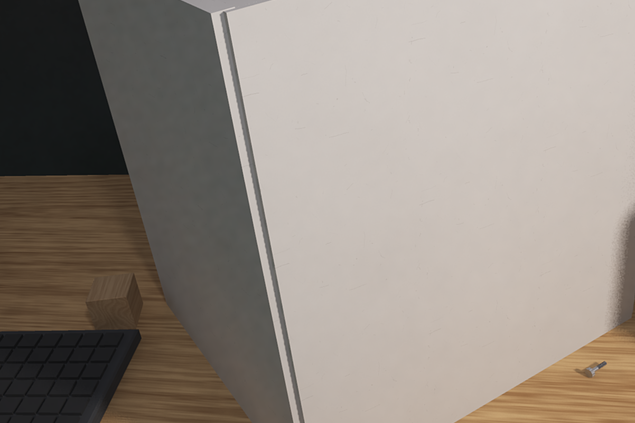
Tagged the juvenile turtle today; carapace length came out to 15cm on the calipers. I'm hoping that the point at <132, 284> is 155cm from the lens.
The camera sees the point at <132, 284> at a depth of 67cm.
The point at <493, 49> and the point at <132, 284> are 40cm apart.
